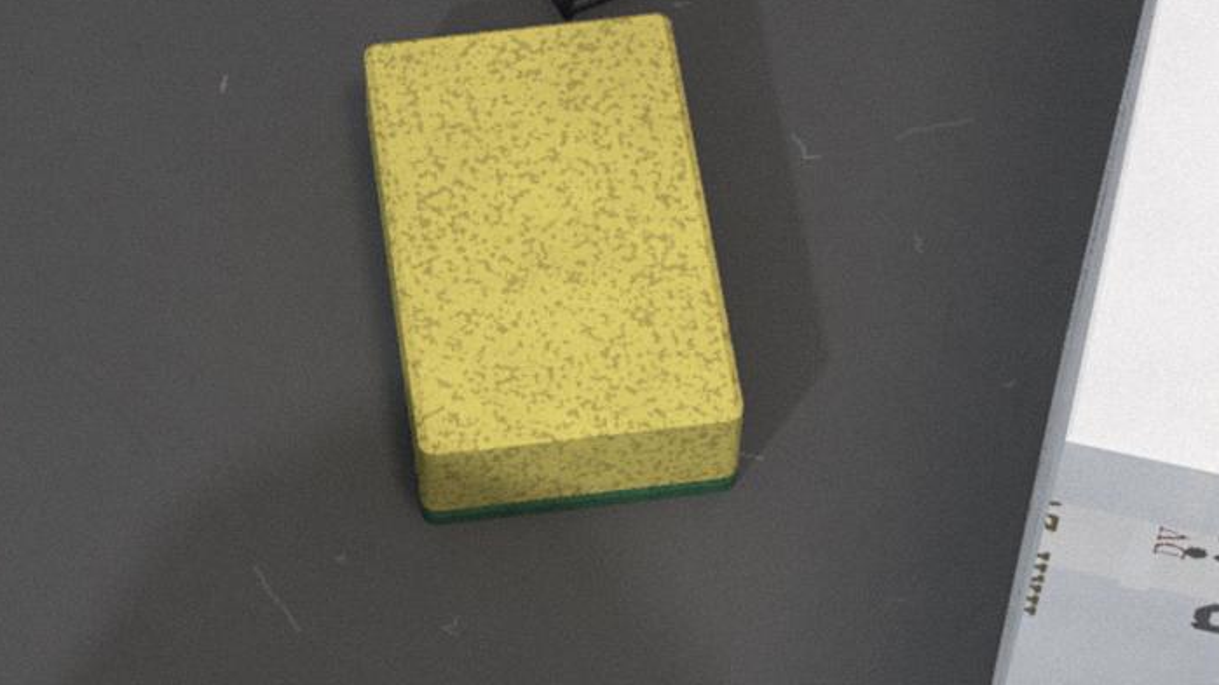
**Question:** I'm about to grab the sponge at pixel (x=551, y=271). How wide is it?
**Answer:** 75 millimetres

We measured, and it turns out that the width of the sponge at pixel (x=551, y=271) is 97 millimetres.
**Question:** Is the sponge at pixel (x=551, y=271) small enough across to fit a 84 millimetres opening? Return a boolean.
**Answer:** False

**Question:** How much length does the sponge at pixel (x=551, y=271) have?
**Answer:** 152 millimetres

